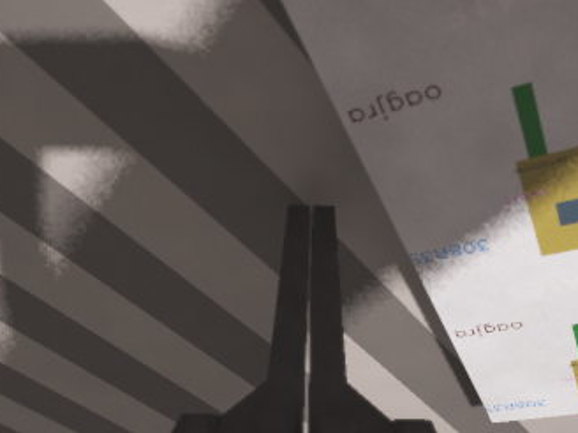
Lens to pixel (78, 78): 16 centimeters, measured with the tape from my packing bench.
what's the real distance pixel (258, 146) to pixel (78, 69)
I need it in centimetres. around 5.6 centimeters
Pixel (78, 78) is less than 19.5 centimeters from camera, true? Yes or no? yes
